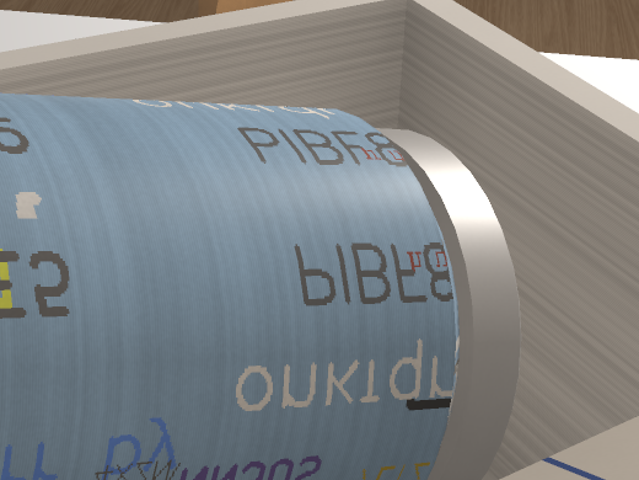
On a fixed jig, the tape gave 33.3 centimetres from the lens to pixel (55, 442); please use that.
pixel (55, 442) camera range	33.3 centimetres
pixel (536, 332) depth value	55.5 centimetres
